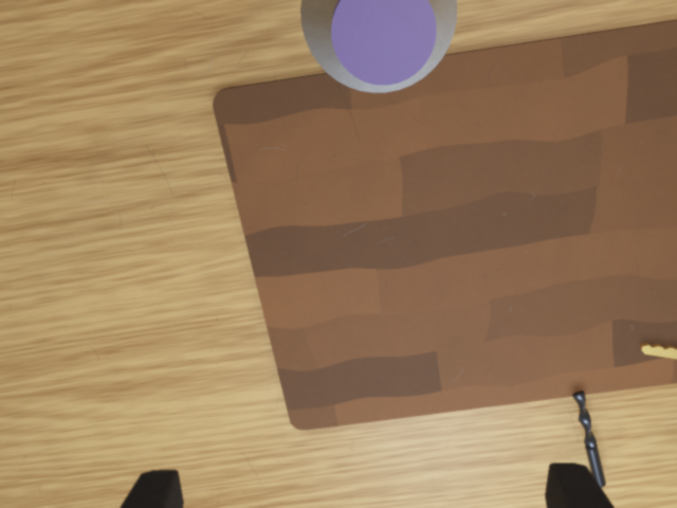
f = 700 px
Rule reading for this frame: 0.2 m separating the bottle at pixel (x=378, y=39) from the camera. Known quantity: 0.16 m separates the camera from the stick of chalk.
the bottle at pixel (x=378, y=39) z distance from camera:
0.2 m
